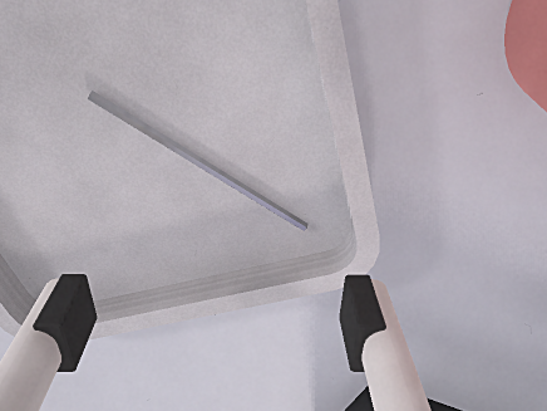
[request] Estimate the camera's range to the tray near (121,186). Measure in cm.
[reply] It's 14.7 cm away.
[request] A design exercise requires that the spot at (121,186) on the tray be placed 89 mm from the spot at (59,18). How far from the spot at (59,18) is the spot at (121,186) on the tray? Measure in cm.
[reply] I get 5.3 cm.
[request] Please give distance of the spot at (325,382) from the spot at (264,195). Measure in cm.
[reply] It's about 10.3 cm.
